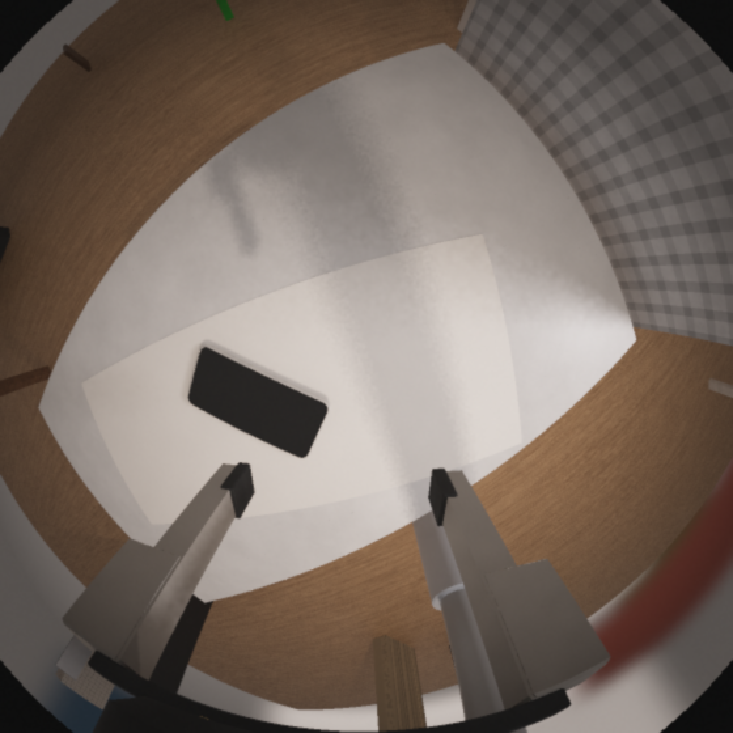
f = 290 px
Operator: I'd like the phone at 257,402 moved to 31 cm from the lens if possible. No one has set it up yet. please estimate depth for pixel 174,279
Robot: It's 26.7 cm away.
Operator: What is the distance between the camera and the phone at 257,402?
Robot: It's about 28.9 cm away.
